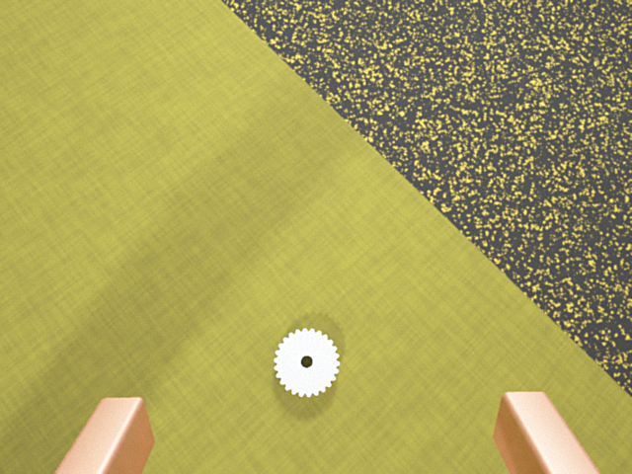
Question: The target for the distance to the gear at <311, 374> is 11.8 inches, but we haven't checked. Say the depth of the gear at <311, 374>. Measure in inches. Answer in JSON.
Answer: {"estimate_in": 13.6}

